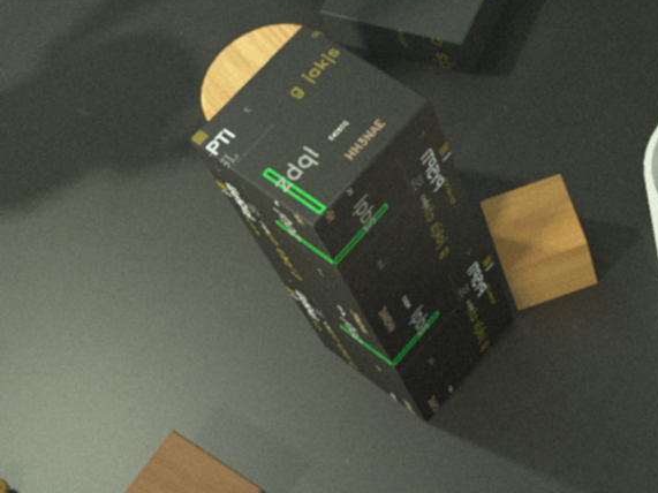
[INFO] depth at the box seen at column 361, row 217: 54.9 cm
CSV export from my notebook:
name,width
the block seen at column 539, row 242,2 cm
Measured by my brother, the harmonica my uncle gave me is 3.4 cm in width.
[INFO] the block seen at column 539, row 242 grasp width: 2 cm
